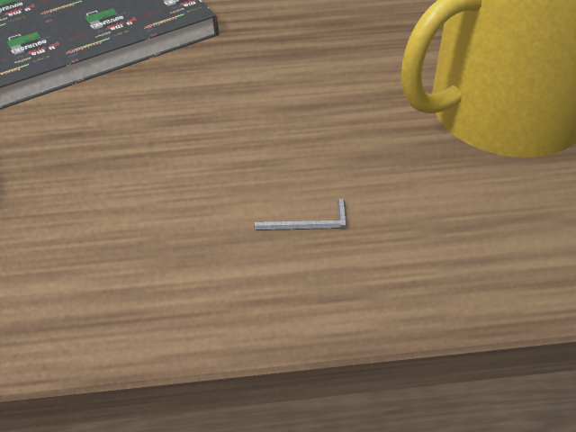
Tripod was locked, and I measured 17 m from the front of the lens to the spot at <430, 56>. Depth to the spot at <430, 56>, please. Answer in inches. It looks closer to 17 inches, so I'd double-check that 17 m.
